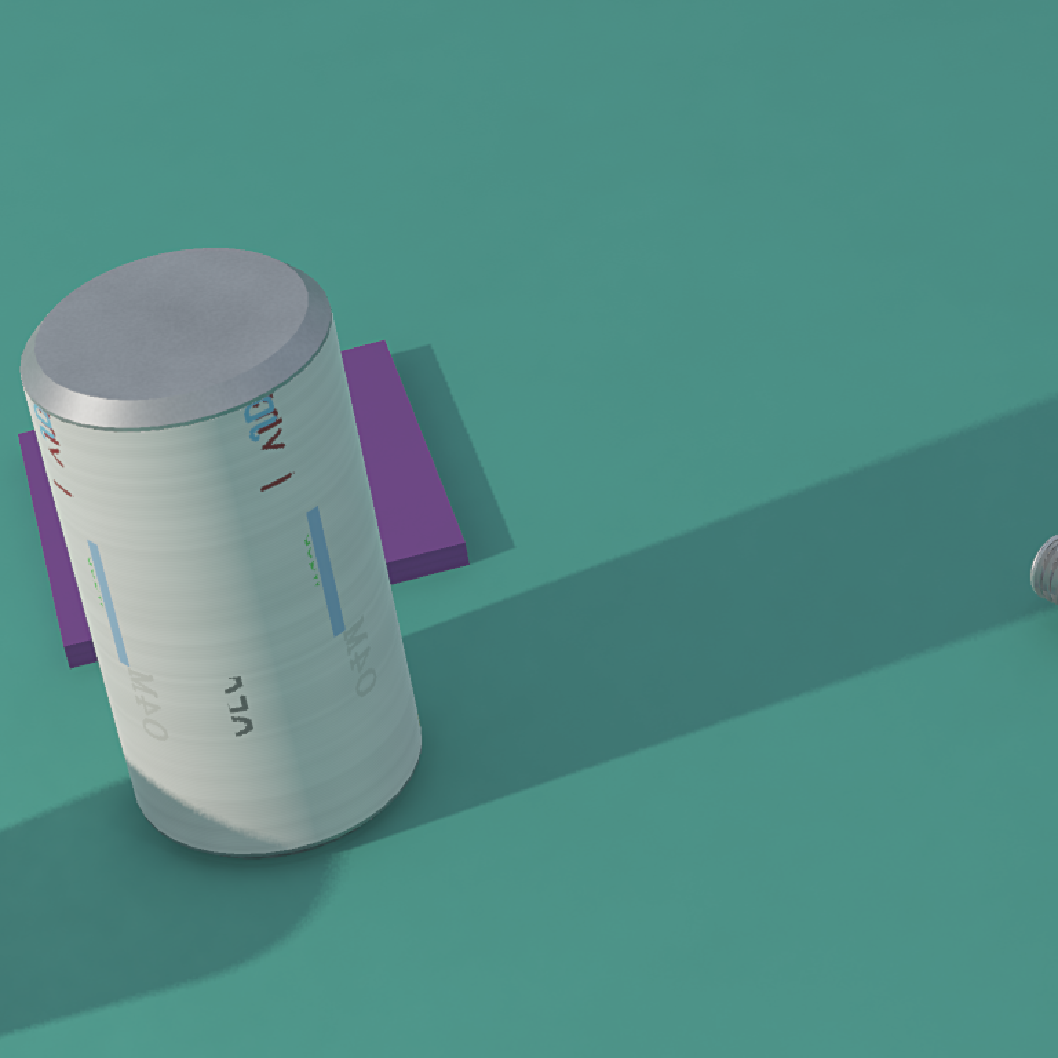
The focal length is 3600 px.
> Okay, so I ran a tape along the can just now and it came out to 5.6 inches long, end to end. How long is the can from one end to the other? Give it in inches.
It's 5.6 inches long.
